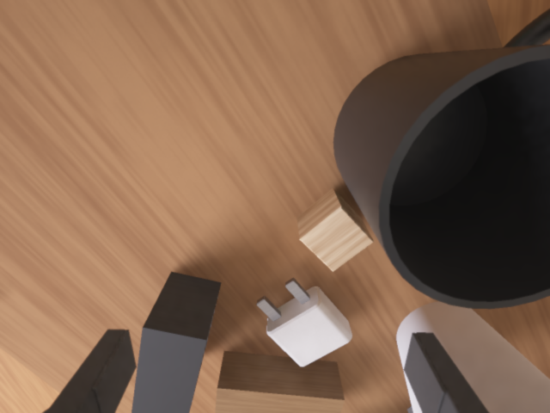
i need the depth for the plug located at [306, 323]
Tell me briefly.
Maybe 7.6in.
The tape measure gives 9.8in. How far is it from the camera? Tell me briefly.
9.8in, going by the figure you gave.
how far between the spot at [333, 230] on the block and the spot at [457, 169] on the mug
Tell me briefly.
3.8in
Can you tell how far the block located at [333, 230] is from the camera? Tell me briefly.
Depth: 8.1in.
